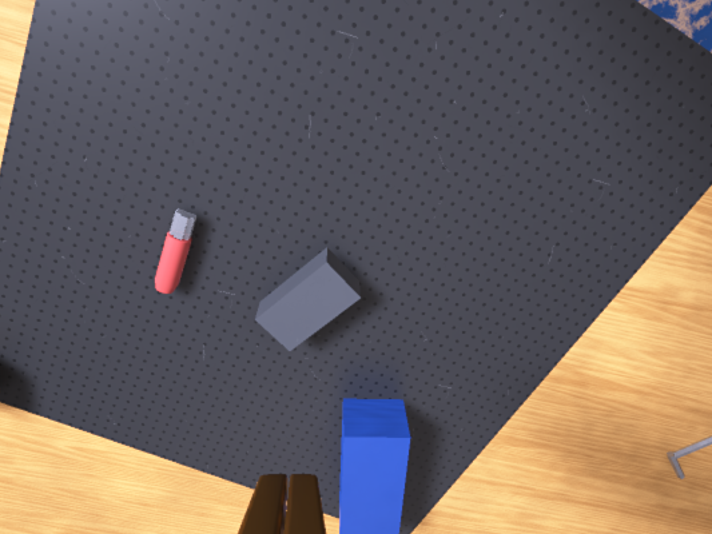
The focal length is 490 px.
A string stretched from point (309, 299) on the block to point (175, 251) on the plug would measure 8.5 centimetres.
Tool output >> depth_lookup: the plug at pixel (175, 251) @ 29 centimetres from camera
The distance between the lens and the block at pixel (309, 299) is 29.7 centimetres.
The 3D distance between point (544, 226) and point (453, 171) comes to 6.9 centimetres.
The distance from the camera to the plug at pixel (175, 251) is 29 centimetres.
